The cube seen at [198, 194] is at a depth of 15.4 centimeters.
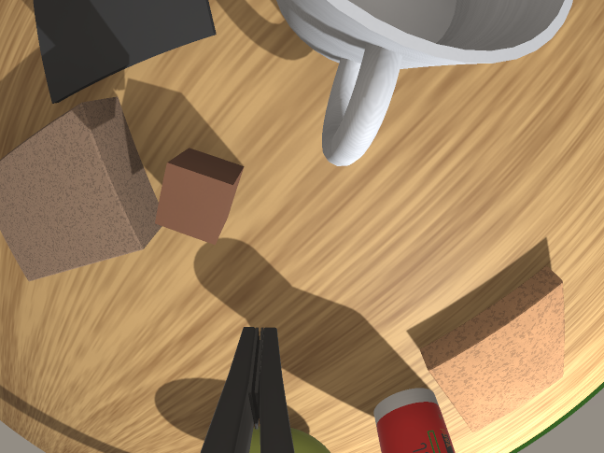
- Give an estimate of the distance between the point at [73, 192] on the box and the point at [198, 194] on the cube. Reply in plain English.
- It comes to 7.9 centimeters.
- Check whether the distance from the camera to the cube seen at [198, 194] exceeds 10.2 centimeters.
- yes
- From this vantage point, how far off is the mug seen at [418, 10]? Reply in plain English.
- The depth is 14.1 centimeters.
